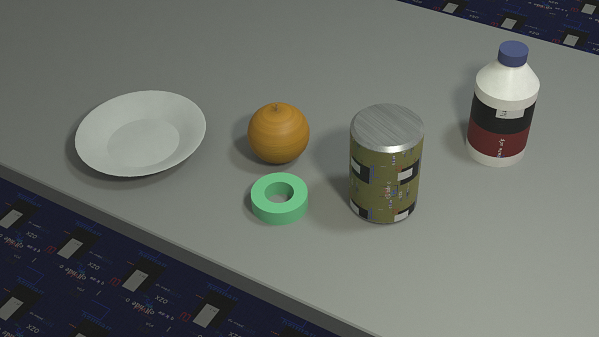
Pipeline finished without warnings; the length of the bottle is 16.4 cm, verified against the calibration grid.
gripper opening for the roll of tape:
6.7 cm
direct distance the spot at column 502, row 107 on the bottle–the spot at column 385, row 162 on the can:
17.6 cm
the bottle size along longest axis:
16.4 cm
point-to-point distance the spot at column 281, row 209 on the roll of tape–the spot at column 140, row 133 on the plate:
25.3 cm
